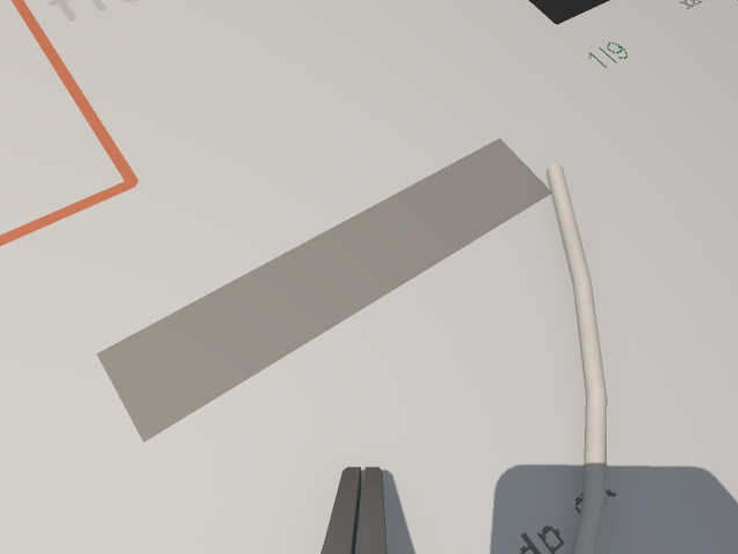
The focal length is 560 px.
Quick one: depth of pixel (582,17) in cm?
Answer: 21.5 centimetres
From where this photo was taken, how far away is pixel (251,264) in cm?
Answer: 15.9 centimetres
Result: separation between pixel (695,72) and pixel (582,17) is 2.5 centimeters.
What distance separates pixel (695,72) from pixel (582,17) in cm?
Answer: 2.5 centimetres
